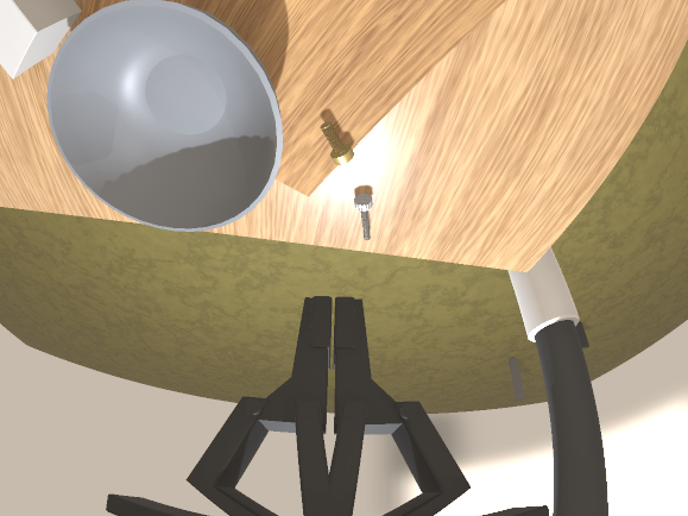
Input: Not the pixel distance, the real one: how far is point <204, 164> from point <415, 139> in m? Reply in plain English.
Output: 0.149 metres or so.
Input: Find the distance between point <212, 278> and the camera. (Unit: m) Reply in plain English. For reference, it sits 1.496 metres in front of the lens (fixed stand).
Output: It's 1.496 metres.
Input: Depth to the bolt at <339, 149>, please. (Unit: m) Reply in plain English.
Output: The camera is 0.204 metres from the bolt at <339, 149>.
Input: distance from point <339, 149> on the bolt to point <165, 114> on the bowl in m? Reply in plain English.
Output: Straight line: 0.124 metres.
